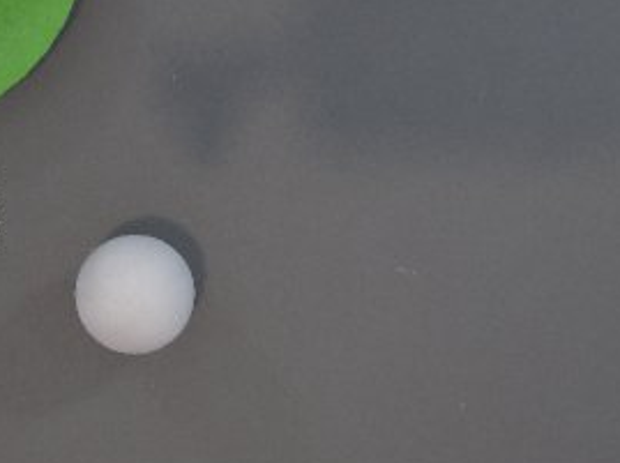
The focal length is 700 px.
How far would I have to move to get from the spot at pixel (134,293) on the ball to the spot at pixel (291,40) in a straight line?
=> About 158 millimeters.
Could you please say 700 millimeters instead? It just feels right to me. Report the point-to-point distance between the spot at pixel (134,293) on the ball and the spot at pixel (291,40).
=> About 158 millimeters.
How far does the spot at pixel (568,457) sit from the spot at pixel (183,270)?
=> About 220 millimeters.
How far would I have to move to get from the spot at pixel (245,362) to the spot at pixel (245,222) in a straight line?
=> About 73 millimeters.
